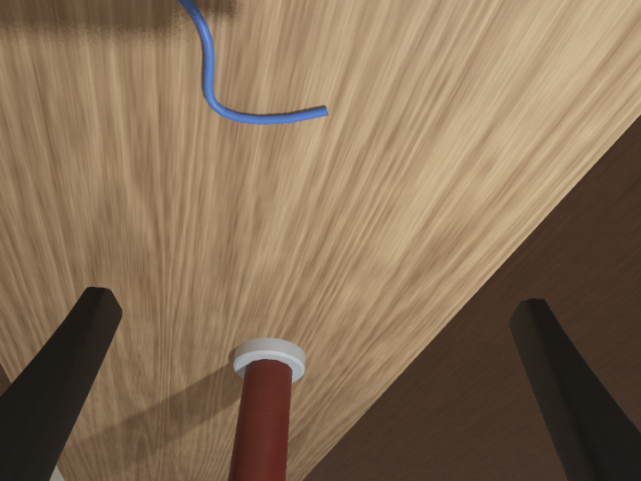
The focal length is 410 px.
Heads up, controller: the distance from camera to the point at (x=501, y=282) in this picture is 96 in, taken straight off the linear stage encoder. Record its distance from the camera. 96 in
